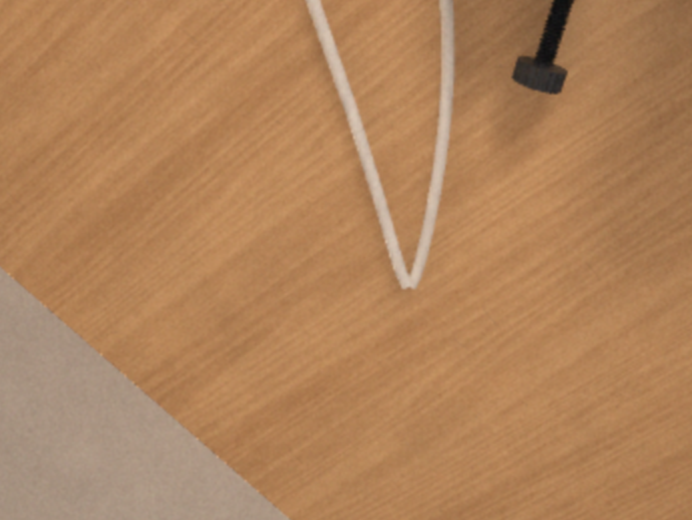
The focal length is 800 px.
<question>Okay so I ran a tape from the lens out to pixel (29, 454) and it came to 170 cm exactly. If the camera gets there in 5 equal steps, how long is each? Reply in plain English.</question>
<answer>That comes to 34 cm.</answer>
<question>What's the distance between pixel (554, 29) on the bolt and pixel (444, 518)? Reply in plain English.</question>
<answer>Pixel (554, 29) on the bolt and pixel (444, 518) are 32.5 cm apart.</answer>
